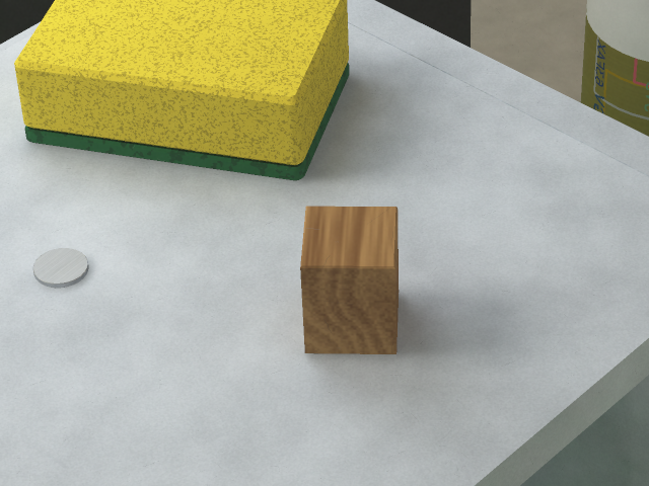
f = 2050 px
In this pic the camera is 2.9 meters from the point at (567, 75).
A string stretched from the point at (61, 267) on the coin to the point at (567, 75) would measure 2.26 meters.
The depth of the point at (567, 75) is 2.9 meters.
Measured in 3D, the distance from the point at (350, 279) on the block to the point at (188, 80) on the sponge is 0.12 meters.
